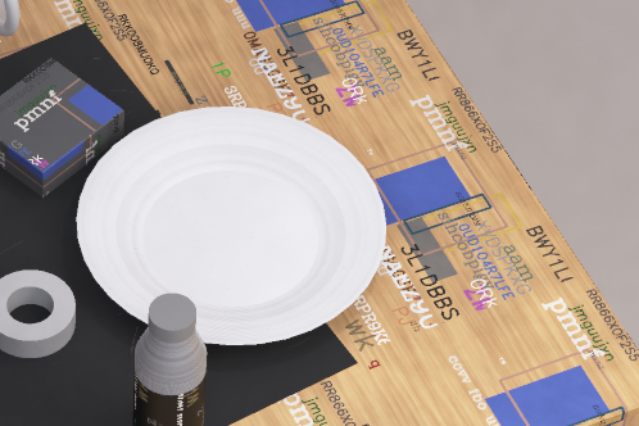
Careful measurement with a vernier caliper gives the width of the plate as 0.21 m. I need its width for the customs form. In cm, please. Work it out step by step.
Physical span ≈ 21.0 cm (from the question)
No estimate is needed, so the answer is 21.0 cm.
